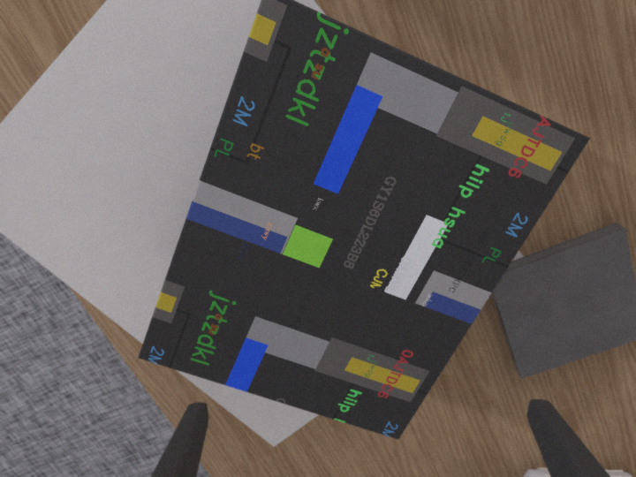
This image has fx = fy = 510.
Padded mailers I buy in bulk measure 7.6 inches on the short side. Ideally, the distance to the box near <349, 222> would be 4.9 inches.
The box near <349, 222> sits 8.2 inches from the camera.
